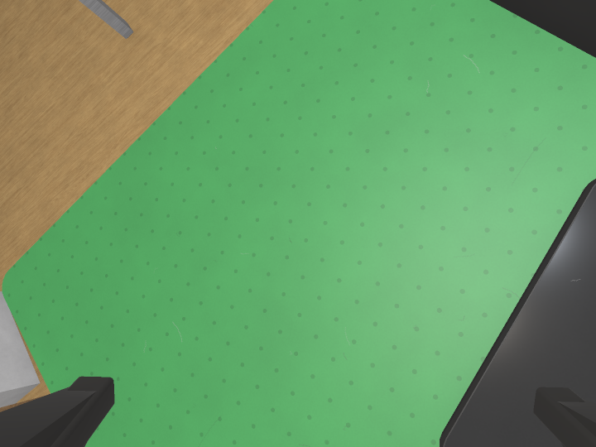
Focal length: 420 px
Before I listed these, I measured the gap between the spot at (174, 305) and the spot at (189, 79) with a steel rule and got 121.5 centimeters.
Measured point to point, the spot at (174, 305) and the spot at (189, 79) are 121.5 centimeters apart.
